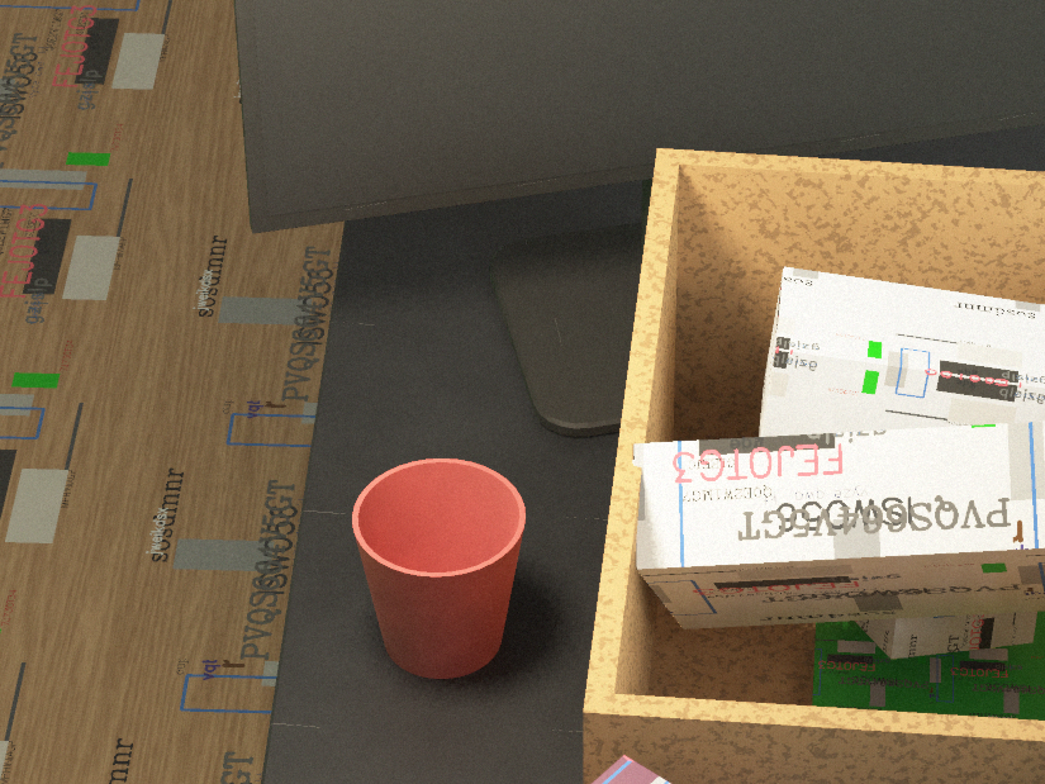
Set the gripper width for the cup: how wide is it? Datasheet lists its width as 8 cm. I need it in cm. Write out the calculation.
True size = 8.0 cm (from the question)
Answer: 8.0 cm
